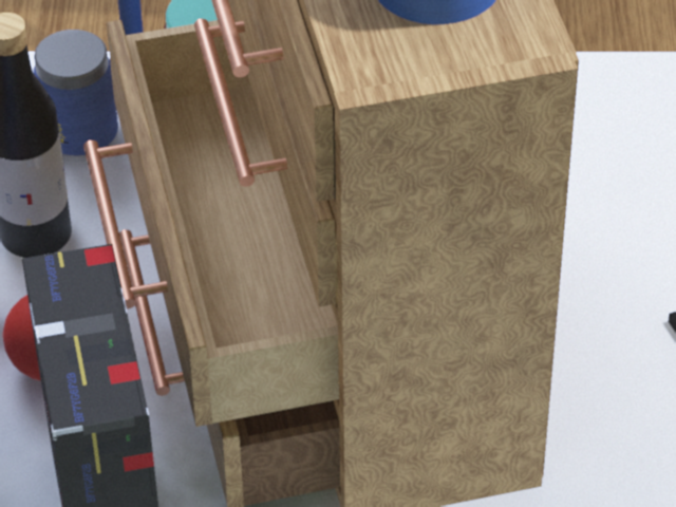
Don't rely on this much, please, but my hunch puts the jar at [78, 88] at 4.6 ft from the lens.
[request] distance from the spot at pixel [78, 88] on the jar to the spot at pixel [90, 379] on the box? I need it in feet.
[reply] ~1.5 ft
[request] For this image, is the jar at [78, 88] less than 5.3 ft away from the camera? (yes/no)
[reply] no
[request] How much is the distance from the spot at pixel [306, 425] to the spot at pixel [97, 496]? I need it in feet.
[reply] It comes to 0.6 ft.
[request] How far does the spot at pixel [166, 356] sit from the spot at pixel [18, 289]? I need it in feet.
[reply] It's about 0.5 ft.
